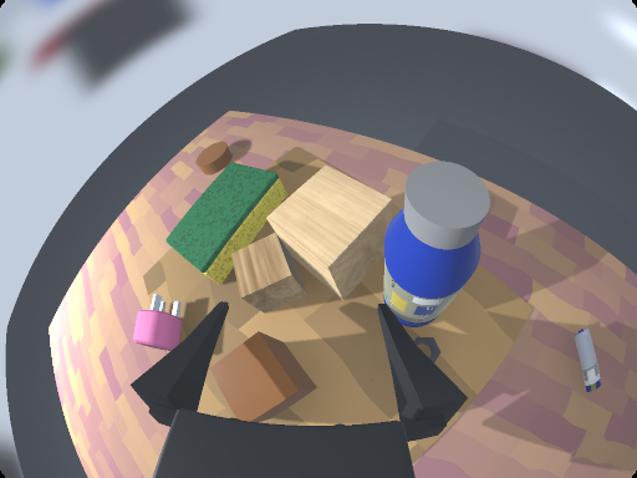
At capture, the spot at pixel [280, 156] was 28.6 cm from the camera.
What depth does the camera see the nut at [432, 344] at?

Around 13.3 cm

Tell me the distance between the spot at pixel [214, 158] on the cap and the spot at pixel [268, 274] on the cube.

Around 21.5 cm

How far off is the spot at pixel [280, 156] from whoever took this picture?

28.6 cm

